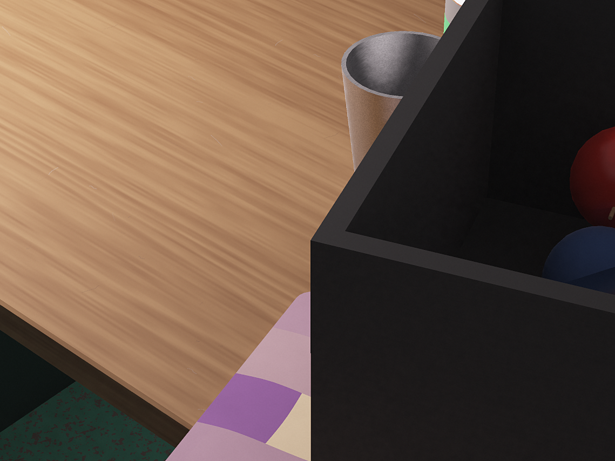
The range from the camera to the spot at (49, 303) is 100 centimetres.
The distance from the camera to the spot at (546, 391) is 77 centimetres.
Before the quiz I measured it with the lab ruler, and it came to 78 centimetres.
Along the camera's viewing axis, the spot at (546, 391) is 78 centimetres out.
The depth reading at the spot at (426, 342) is 79 centimetres.
